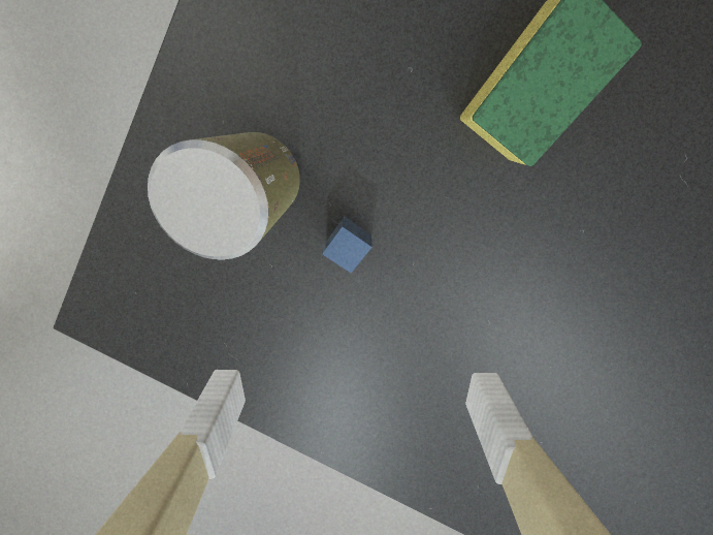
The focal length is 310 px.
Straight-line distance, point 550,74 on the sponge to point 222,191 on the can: 22.9cm.
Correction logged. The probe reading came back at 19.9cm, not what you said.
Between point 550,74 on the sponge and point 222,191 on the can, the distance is 19.9cm.
